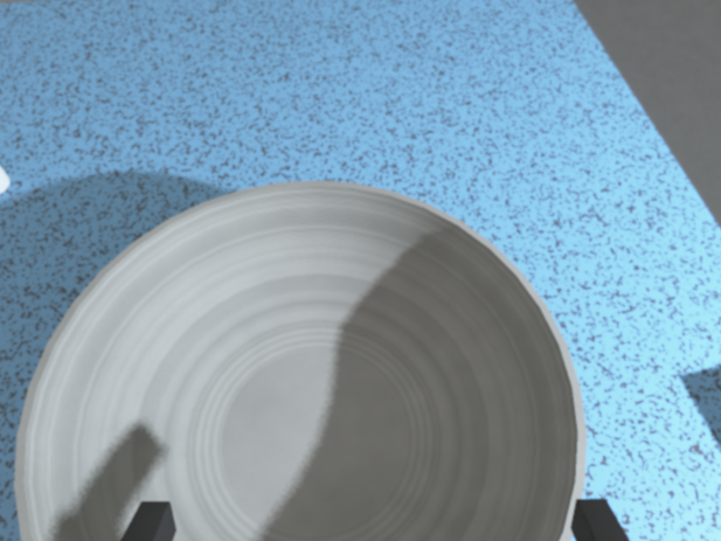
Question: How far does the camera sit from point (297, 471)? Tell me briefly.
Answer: Estimated at 9.3 inches.

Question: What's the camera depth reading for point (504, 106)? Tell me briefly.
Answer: 14.5 inches from the camera.

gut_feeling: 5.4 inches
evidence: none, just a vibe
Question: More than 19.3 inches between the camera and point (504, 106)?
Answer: No

